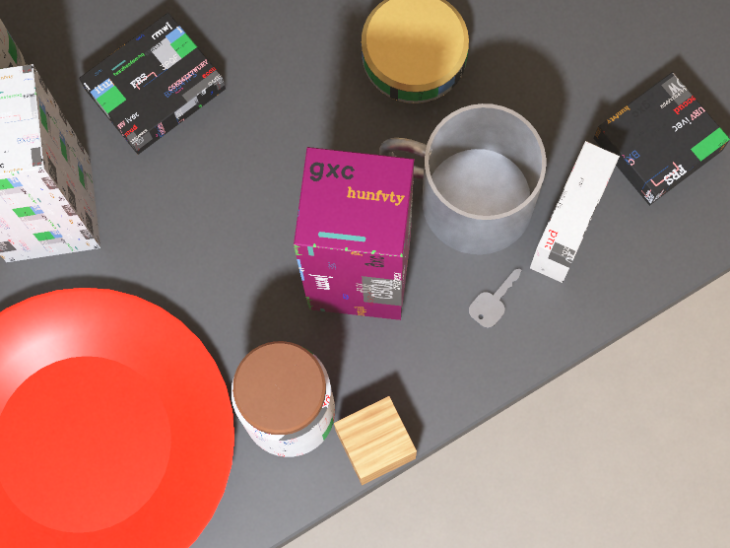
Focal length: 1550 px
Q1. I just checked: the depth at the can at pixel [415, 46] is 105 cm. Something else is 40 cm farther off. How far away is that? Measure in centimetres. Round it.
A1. 145

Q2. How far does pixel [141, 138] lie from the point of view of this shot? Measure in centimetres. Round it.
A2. 105

